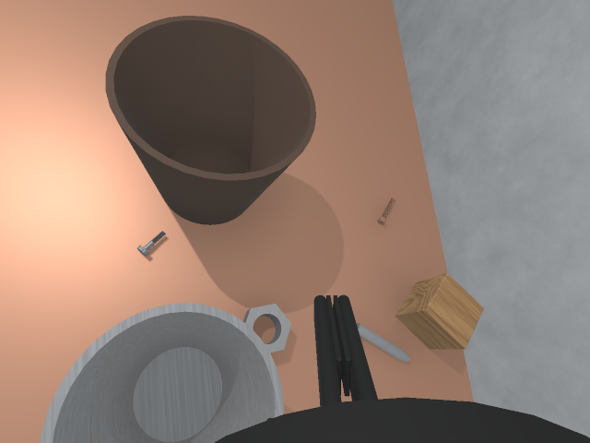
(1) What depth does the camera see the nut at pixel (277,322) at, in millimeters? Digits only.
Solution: 185
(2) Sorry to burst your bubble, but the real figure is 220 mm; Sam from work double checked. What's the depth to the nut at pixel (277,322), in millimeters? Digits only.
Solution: 220
